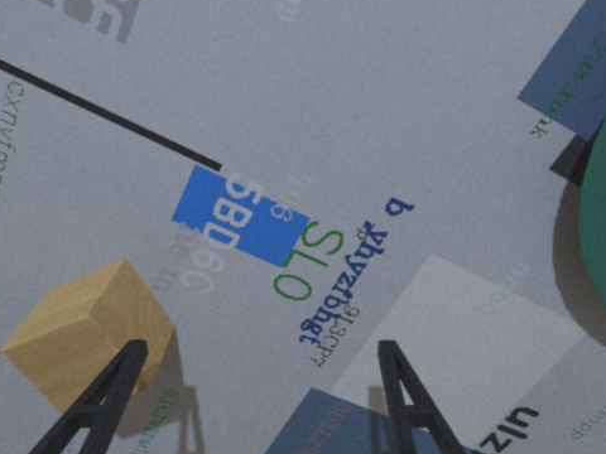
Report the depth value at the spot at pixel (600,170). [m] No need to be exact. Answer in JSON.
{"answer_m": 0.14}

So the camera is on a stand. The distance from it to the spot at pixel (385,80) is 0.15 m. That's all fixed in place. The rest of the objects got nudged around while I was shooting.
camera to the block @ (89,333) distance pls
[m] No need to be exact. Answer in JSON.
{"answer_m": 0.15}

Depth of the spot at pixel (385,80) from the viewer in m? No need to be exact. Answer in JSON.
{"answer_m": 0.15}

